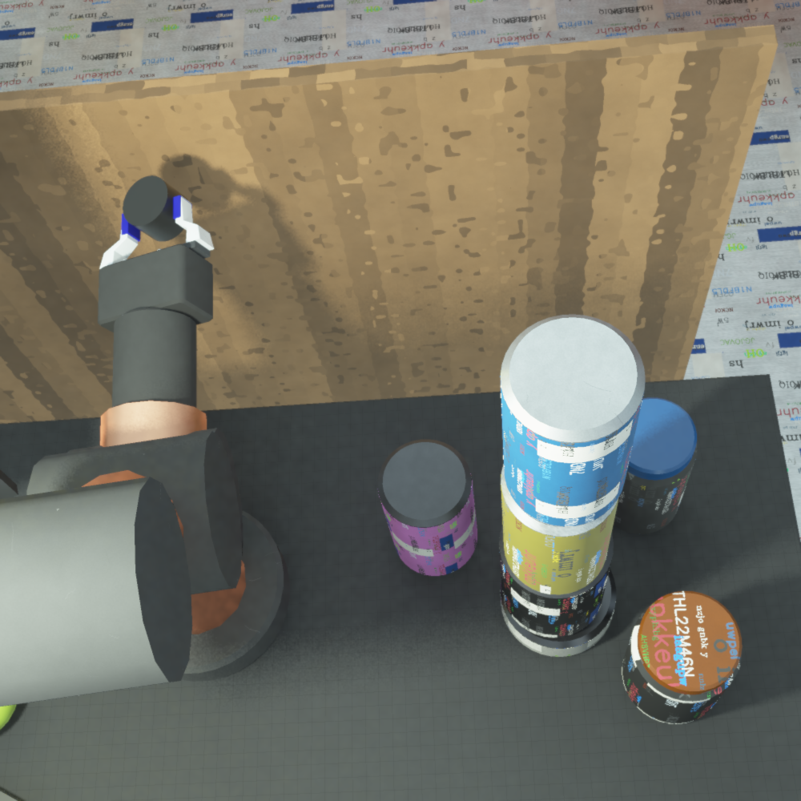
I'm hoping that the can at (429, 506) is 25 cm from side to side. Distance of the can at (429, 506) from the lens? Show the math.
Physical span ~ 6.2 cm
Edges: (384, 514), (473, 501)
Span in pixels = sqrt((473 - 384)**2 + (514 - 501)**2) = 90 px
Focal length ~ 1140 px
Depth = focal length * physical span / span in pixels = 1140 * 6.2 / 90 = 78.5 cm
